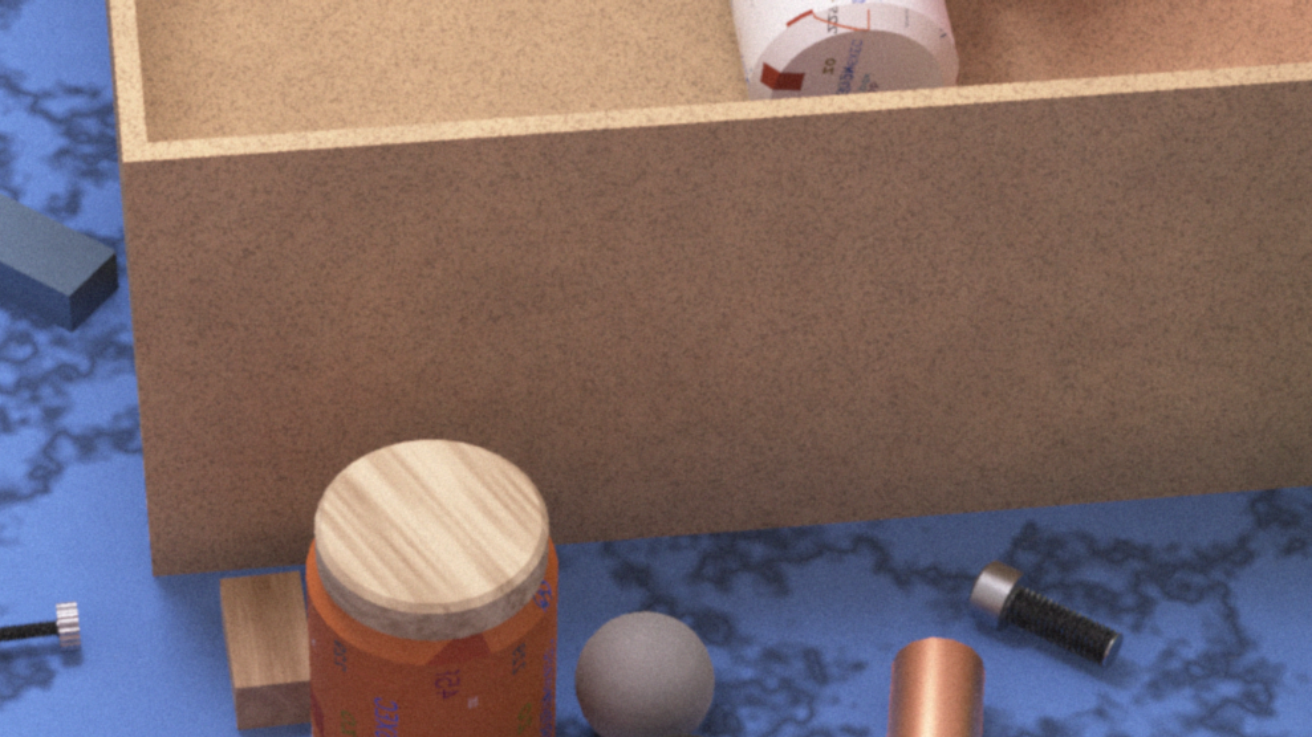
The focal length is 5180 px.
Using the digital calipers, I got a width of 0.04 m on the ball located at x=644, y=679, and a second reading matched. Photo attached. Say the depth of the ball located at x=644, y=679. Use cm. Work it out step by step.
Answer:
Real size = 4.0 cm (your figure)
Endpoints: (577, 698), (709, 658)
Apparent size = √((709 - 577)² + (698 - 658)²) = 138 px
Depth = focal length · real size / apparent size = 5180 · 4.0 / 138 = 150.1 cm
